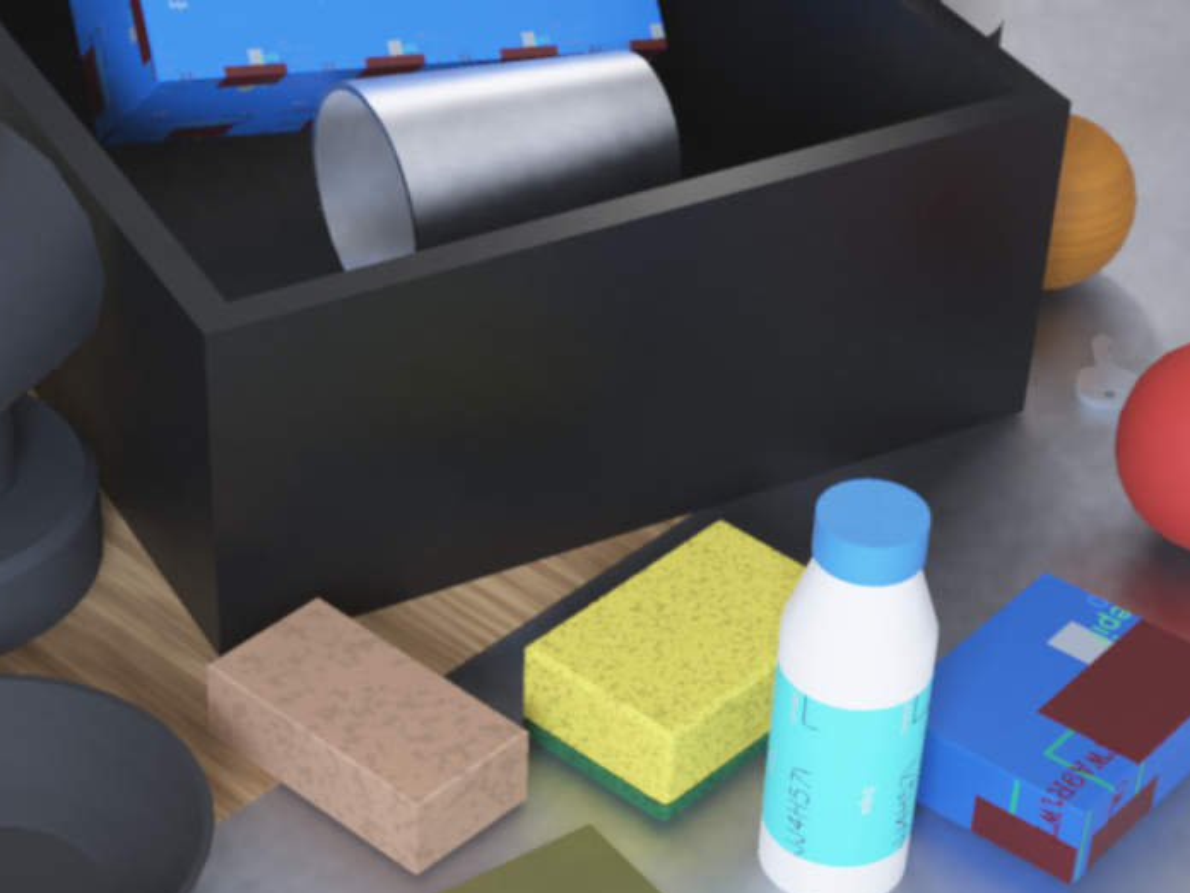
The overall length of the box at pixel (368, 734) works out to 3.6 in.
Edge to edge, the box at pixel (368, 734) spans 2.1 in.
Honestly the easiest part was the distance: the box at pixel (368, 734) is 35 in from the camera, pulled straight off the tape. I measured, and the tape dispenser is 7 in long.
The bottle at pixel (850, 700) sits 32.6 in from the camera.
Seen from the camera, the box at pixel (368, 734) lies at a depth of 35 in.
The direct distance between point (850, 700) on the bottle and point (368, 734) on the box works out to 5.7 in.
